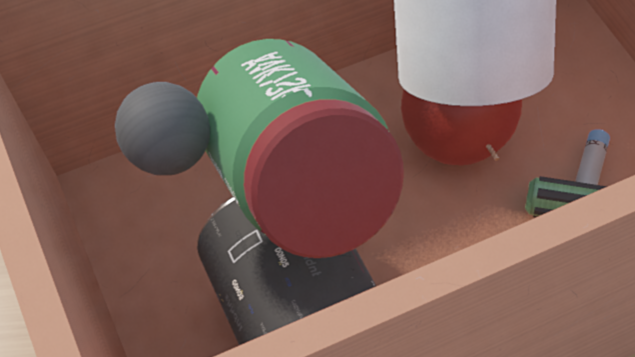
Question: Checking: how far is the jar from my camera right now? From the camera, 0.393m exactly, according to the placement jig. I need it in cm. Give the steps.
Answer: Depth = 39.3 cm (as stated)
So the depth is 39.3 cm.
